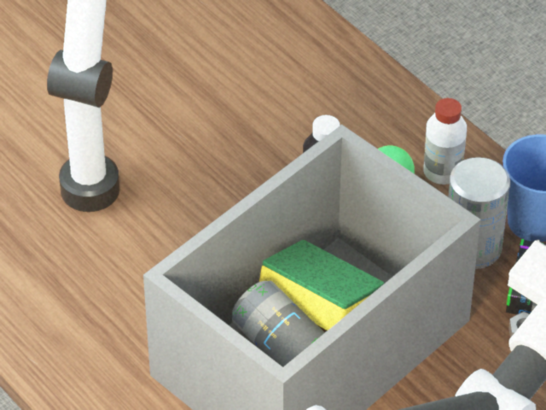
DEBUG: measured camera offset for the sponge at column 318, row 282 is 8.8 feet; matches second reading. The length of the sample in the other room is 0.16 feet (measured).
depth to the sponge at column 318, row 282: 8.8 feet
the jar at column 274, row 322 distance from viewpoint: 8.6 feet
